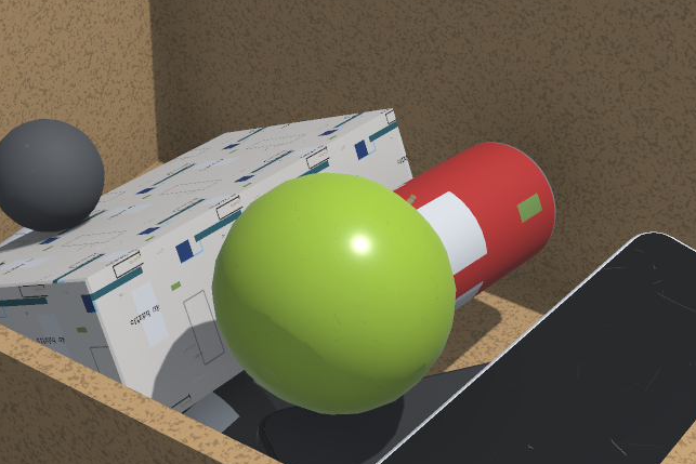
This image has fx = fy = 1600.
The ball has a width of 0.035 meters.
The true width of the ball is 0.035 meters.
